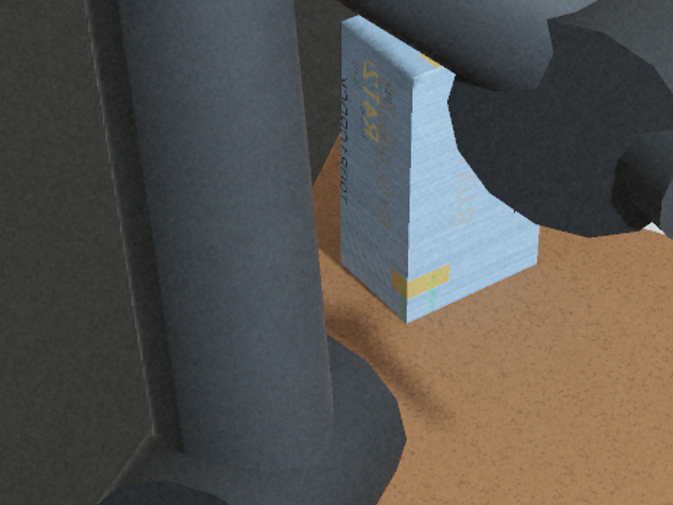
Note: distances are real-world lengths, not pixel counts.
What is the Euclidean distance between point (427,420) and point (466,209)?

12.1 centimeters

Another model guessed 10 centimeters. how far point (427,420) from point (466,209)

12.1 centimeters

